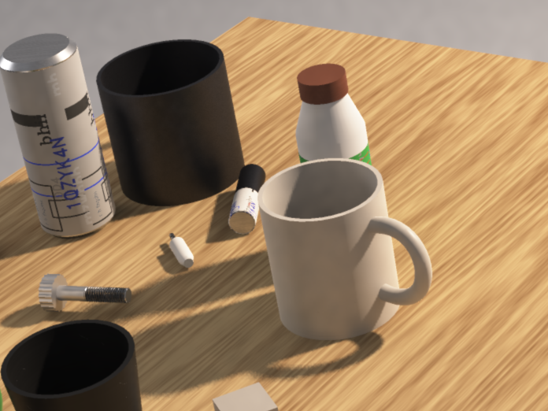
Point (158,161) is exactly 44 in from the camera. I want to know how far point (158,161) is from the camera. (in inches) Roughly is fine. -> It's 44 in away.
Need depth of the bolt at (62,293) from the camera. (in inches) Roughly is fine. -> The camera is 41 in from the bolt at (62,293).
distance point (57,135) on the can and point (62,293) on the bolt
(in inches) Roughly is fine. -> Straight line: 4 in.
